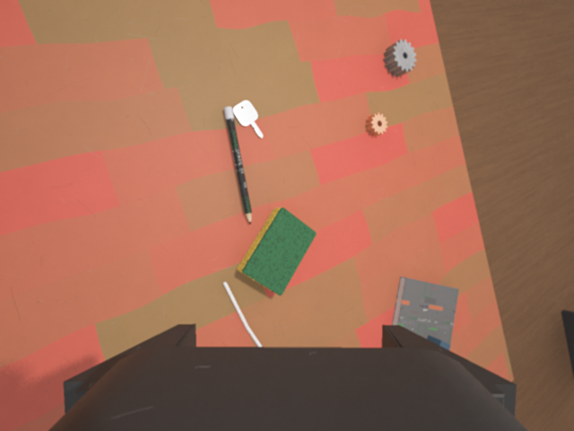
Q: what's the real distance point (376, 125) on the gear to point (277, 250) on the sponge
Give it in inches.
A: 9.9
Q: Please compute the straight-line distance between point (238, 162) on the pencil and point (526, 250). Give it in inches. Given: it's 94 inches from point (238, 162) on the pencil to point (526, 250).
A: 94
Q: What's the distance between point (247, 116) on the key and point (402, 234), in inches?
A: 12.5
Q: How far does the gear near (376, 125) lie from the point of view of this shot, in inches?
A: 19
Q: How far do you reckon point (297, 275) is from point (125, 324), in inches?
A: 8.5
